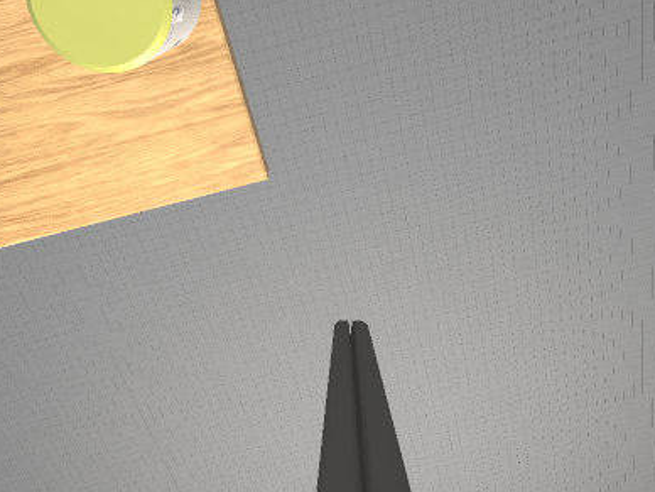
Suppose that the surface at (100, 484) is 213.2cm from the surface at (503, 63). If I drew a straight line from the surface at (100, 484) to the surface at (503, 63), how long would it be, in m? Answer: 2.132 m
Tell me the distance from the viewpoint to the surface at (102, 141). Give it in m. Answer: ~0.527 m
